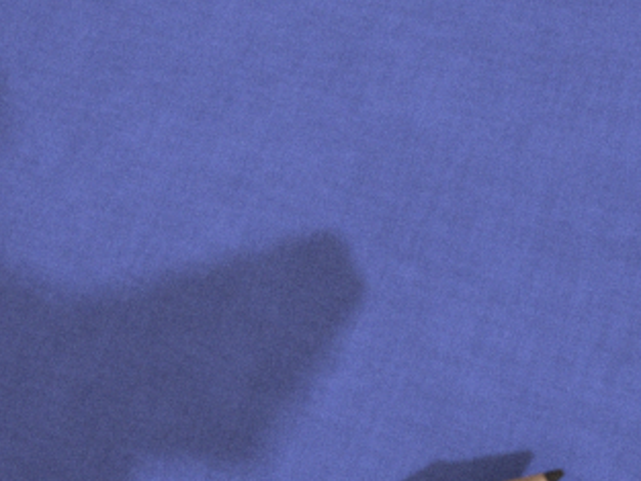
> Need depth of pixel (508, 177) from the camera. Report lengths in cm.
17cm.
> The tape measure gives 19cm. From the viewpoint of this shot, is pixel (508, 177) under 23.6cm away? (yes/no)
Yes.
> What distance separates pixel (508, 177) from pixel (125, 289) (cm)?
12.7cm.
